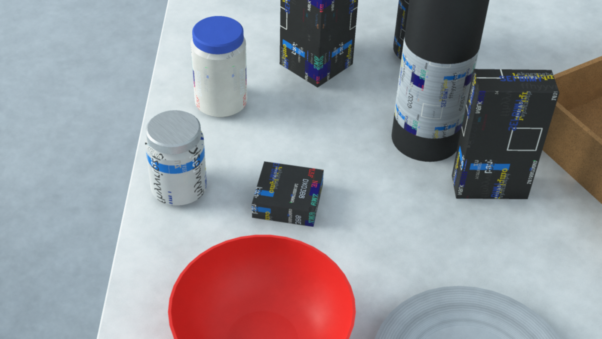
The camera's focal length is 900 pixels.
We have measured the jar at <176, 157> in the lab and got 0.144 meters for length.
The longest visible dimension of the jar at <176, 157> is 0.144 meters.
